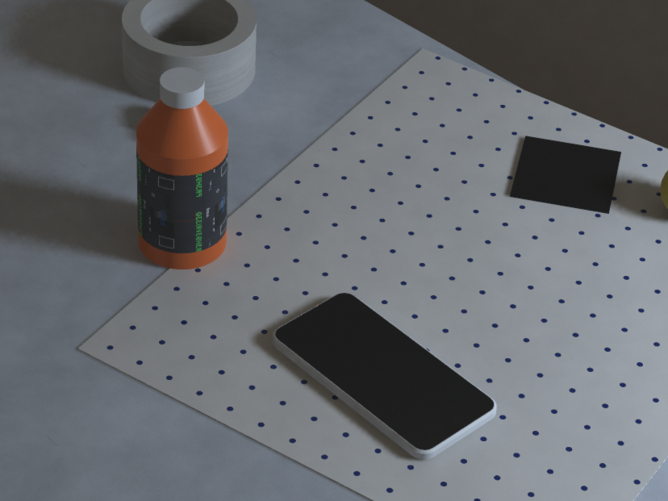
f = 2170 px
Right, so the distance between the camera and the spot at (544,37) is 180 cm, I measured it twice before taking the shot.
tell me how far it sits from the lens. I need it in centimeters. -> Depth: 180 cm.
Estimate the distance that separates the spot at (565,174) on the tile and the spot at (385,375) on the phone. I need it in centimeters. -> 24 cm
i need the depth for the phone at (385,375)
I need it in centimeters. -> That's 129 cm.
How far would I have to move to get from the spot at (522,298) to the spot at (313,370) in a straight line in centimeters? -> I get 15 cm.
